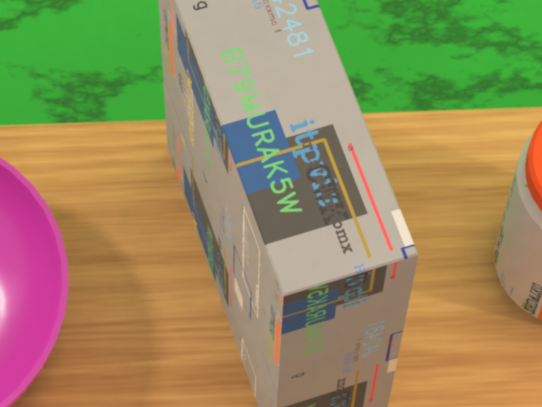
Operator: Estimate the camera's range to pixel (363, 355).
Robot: The range from the camera to pixel (363, 355) is 93.7 centimetres.
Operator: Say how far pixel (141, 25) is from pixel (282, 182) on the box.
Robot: The direct distance between pixel (282, 182) on the box and pixel (141, 25) works out to 59 centimetres.
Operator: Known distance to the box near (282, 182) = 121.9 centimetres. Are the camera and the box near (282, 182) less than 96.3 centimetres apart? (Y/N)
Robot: N.
